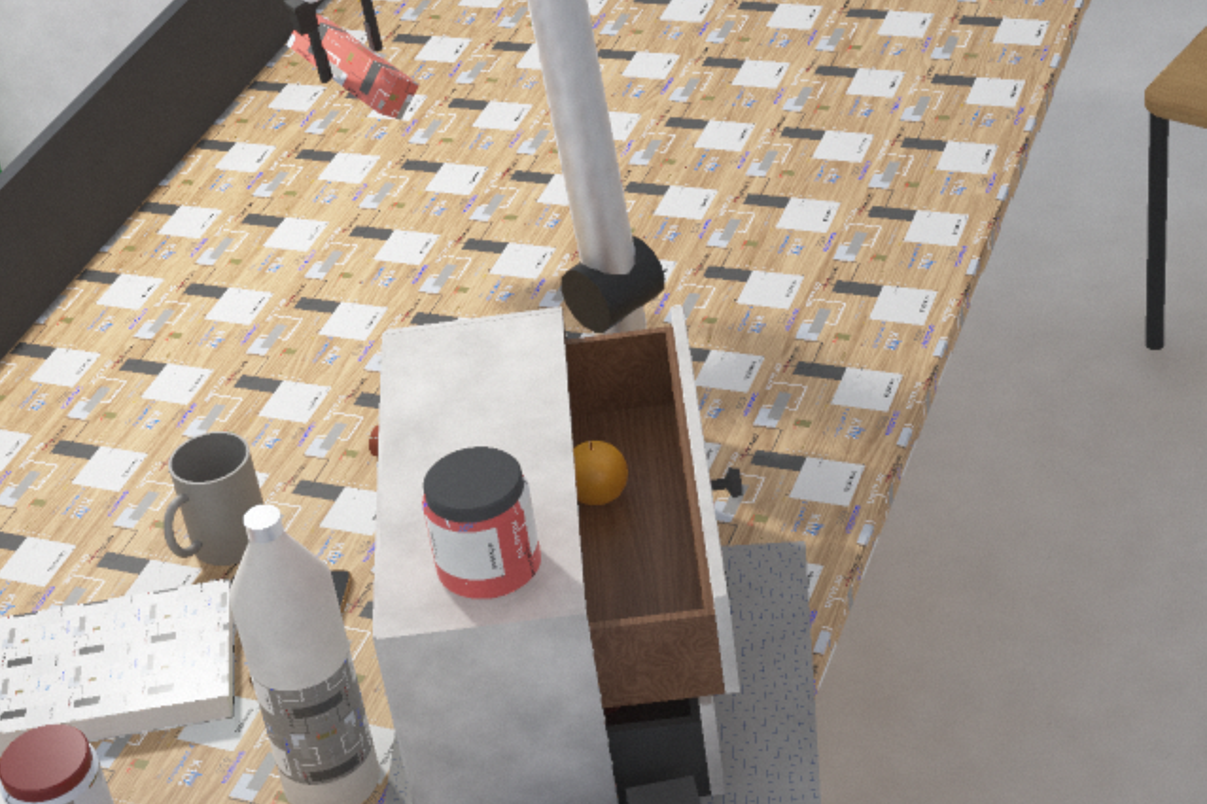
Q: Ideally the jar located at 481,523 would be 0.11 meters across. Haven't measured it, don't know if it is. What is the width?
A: about 0.08 meters
